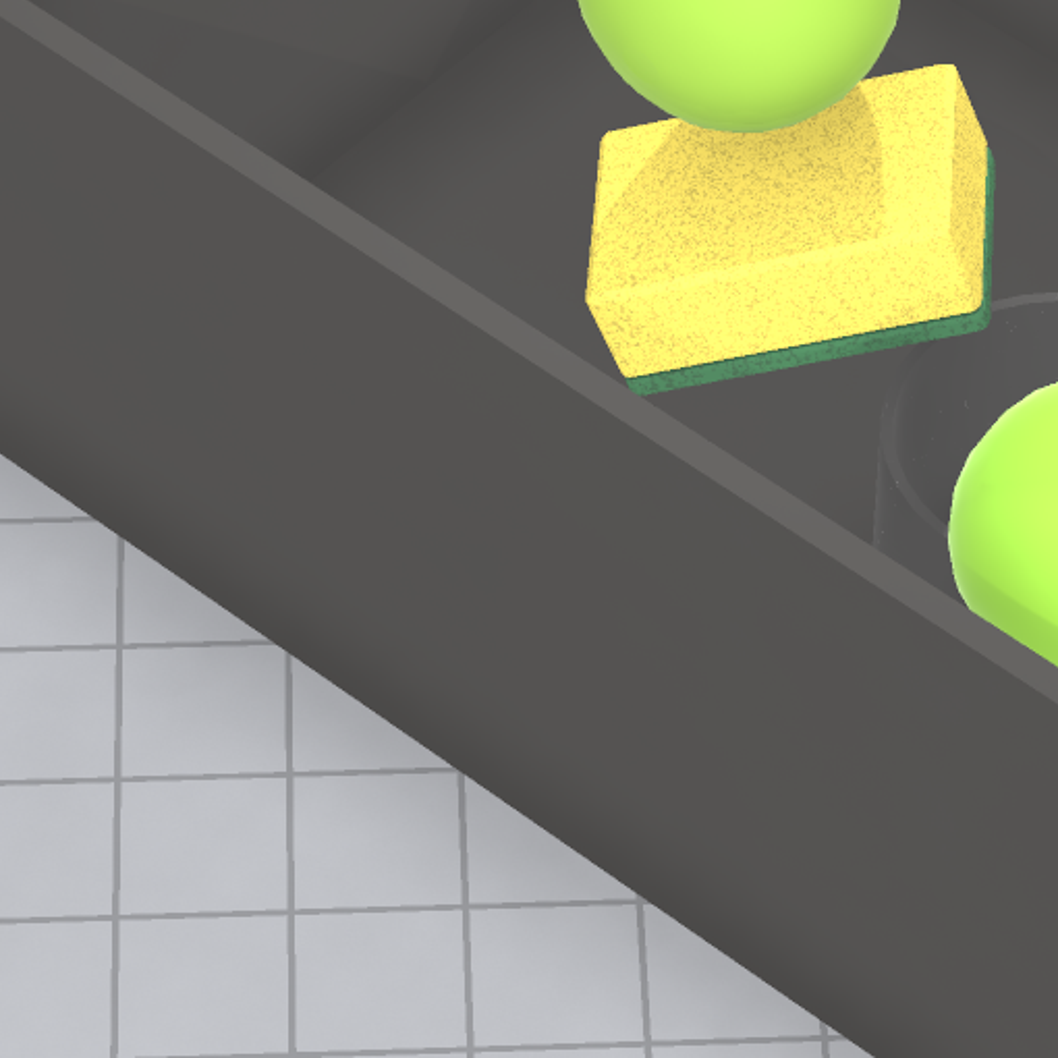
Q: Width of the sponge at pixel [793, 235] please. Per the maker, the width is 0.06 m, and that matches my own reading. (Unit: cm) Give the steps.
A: True span = 6.0 cm (as stated)
There's nothing to calculate: the width is 6.0 cm.
